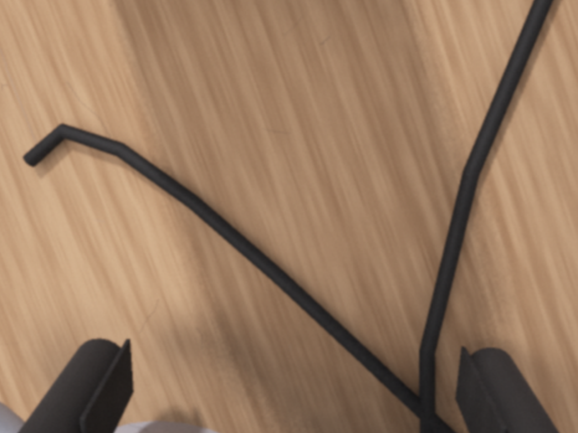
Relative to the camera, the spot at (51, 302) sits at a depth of 15 centimeters.
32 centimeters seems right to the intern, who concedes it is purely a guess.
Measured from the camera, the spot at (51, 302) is 15 centimeters away.
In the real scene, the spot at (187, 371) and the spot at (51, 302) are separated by 3.8 centimeters, point to point.
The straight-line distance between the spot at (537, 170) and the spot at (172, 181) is 7.9 centimeters.
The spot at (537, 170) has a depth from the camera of 12.5 centimeters.
